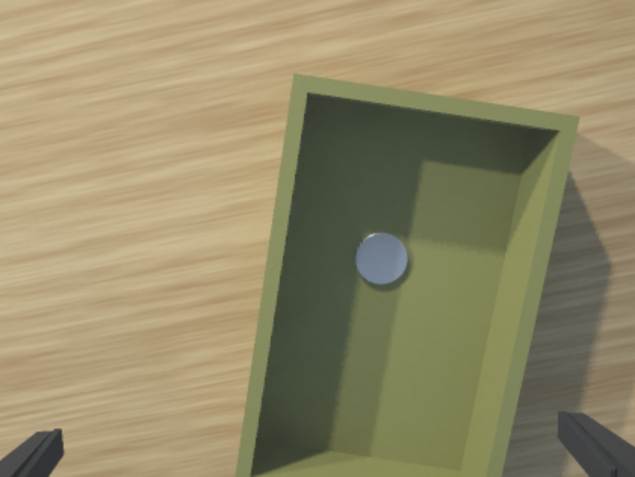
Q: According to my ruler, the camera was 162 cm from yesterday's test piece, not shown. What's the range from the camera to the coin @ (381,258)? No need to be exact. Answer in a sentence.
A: It's 25 cm away.
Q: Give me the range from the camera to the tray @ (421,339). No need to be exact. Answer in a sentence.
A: It's roughly 26 cm from the lens.
